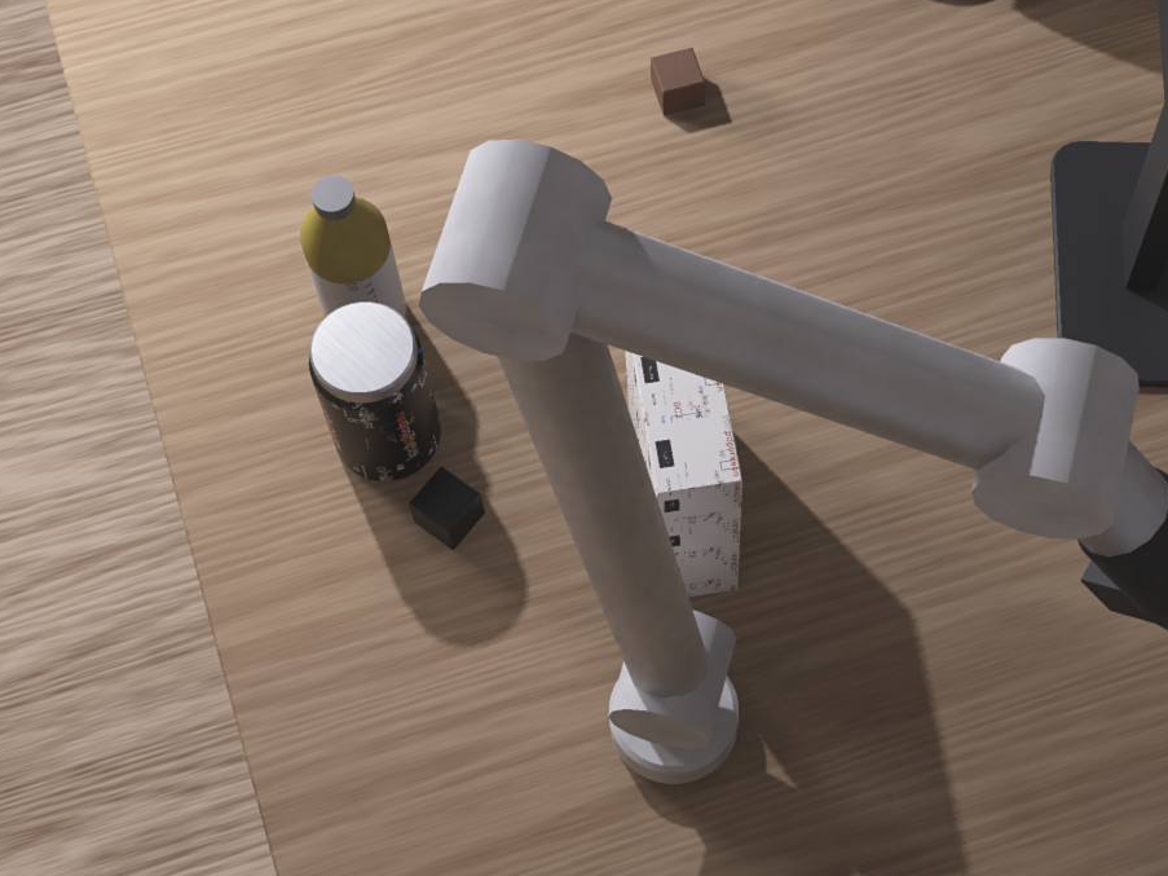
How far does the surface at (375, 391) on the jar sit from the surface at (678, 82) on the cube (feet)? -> Close to 1.3 ft.
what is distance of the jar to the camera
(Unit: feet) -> The jar sits about 5.3 ft away.
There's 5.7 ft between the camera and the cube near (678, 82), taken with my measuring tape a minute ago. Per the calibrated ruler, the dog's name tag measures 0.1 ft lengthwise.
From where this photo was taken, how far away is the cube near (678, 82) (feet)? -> Depth: 5.7 ft.
